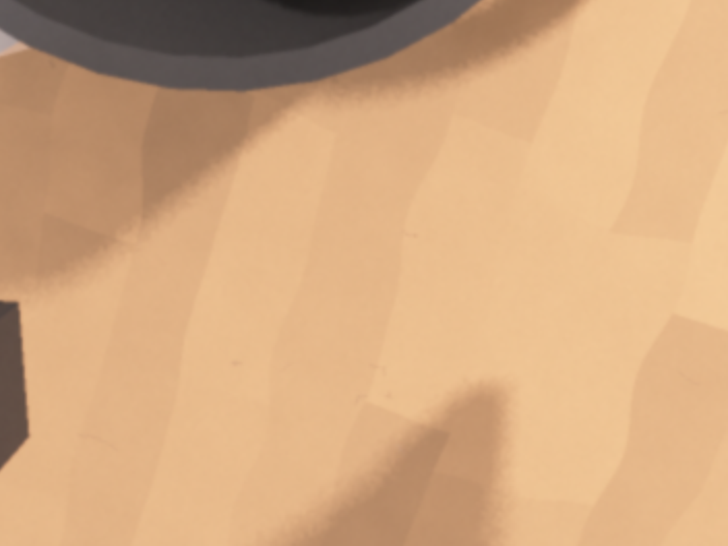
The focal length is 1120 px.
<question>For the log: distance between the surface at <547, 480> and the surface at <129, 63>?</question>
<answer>Around 15 cm, point to point.</answer>
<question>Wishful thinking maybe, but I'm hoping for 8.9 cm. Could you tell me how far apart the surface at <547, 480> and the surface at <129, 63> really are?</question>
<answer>Roughly 15 cm in a straight line.</answer>
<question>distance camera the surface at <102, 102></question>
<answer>Estimated at 21.1 cm.</answer>
